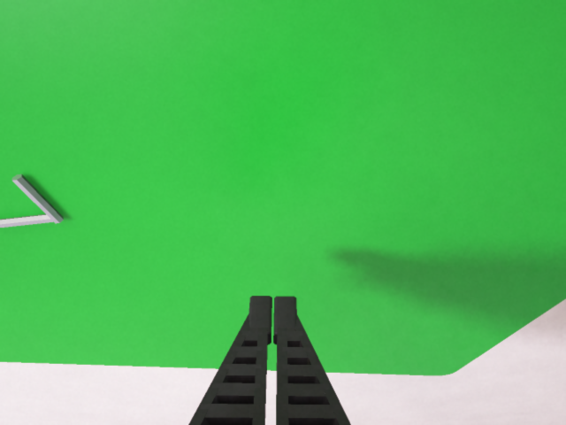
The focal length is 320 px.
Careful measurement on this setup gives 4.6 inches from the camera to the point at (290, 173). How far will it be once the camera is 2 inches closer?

2.6 inches

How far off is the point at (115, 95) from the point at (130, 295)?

5 inches

